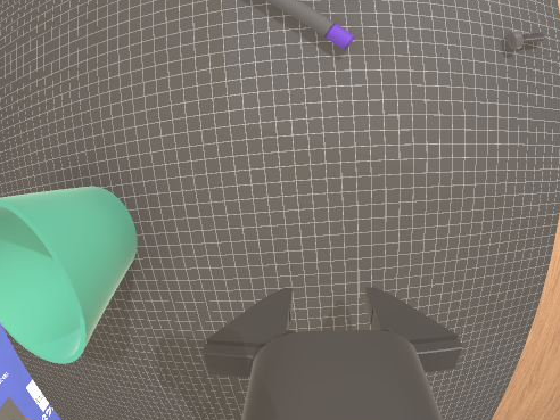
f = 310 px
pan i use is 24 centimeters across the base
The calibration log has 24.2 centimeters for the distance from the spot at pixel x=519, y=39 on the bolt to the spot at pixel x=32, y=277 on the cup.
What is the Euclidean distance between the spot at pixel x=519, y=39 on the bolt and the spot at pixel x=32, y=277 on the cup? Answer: 24.2 centimeters
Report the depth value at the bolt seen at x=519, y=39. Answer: 9.1 centimeters
